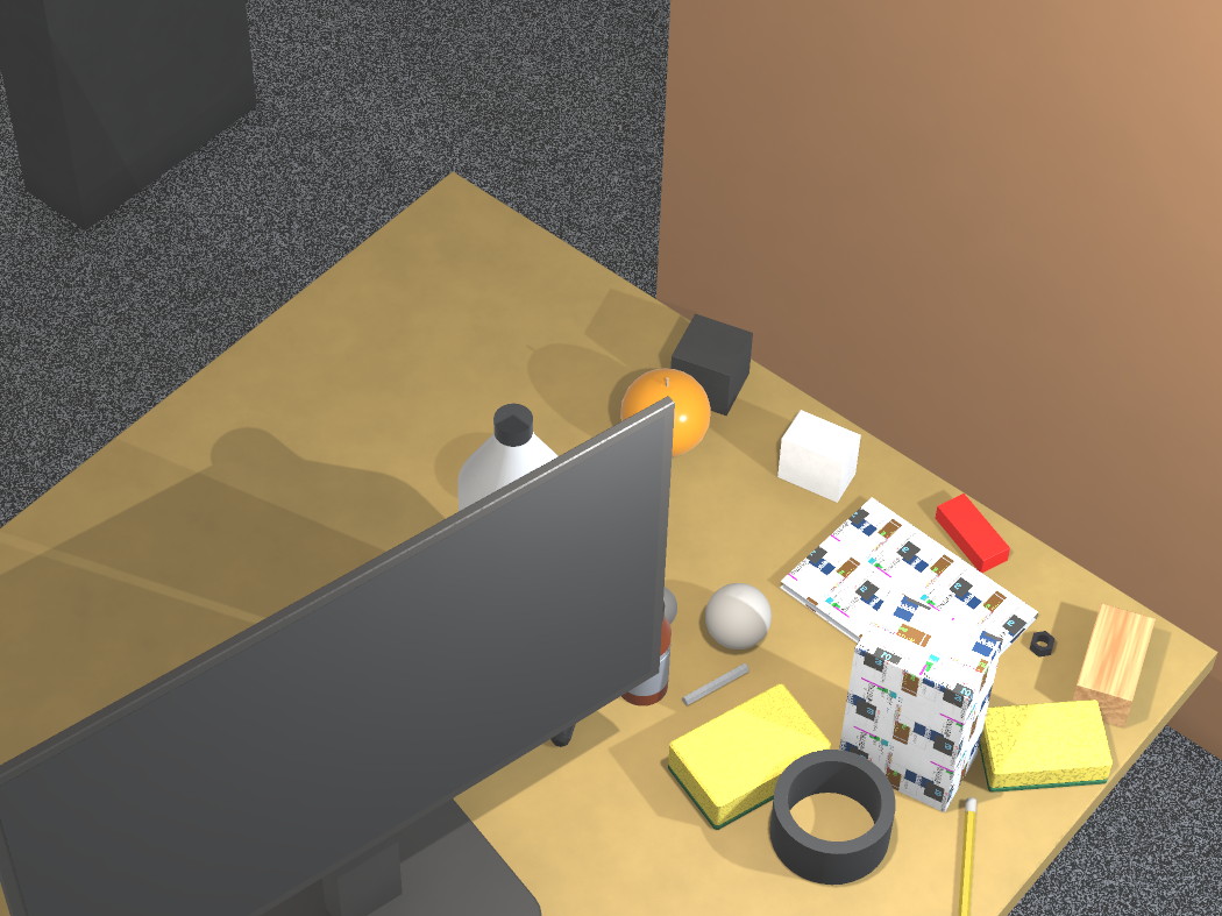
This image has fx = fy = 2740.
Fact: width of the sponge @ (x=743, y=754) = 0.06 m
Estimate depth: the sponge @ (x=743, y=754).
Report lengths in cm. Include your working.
True size ≈ 6.0 cm (given)
Edge pixels: (725, 712), (772, 798)
Size in pixels = √((772 − 725)² + (798 − 712)²) = 98 px
Depth = focal length × true size / size in pixels = 2740 × 6.0 / 98 = 167.8 cm
